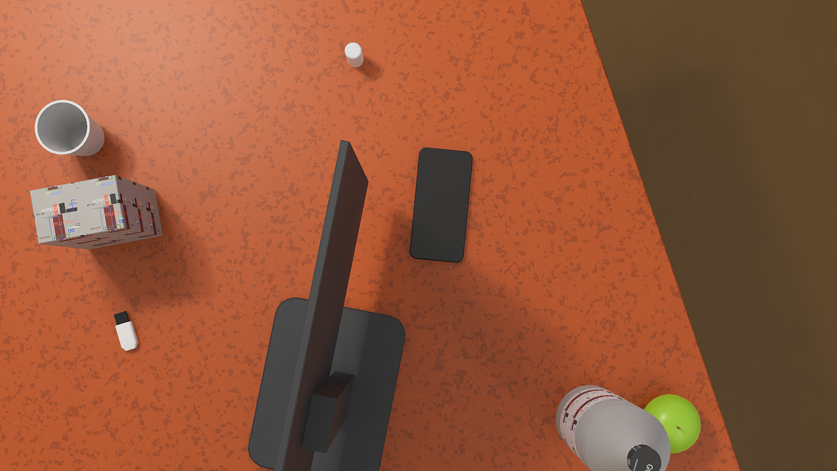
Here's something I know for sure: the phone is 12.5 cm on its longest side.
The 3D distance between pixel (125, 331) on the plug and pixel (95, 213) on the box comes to 18.1 cm.
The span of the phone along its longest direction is 12.5 cm.
